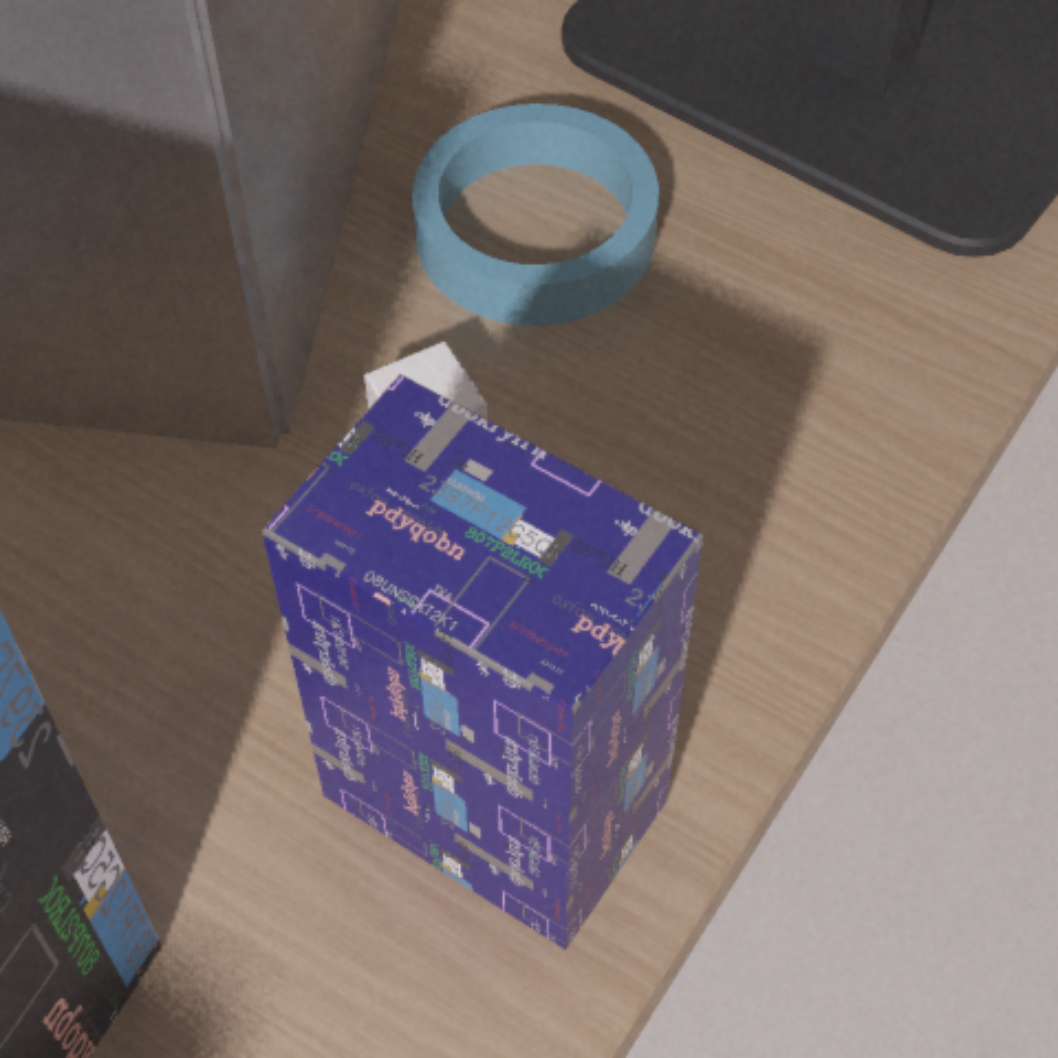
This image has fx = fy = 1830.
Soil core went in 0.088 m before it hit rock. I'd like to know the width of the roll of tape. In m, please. The roll of tape: about 0.093 m.
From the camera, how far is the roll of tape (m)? It's about 0.748 m away.
